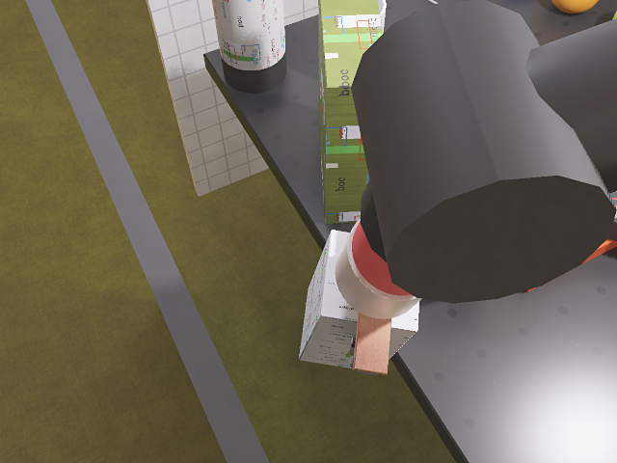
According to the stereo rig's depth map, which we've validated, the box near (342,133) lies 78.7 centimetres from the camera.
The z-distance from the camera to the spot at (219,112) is 174 centimetres.
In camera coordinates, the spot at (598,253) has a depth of 89.6 centimetres.
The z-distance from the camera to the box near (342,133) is 78.7 centimetres.
